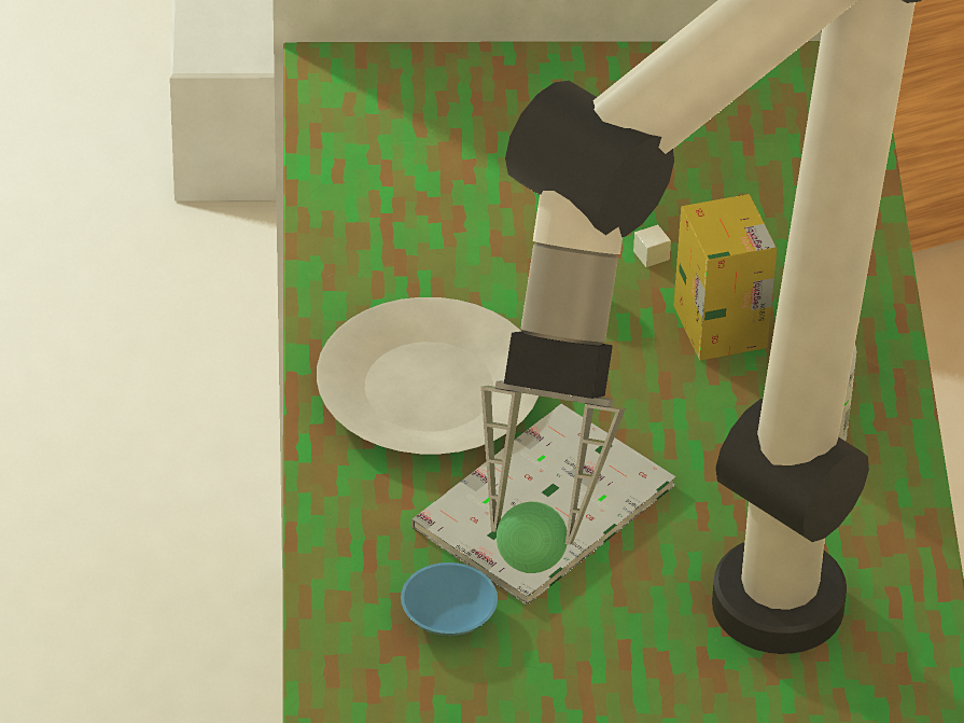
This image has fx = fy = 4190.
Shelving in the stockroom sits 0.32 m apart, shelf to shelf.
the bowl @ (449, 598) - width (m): 0.09
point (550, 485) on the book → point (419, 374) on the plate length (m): 0.19
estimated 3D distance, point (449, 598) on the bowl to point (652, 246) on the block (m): 0.49
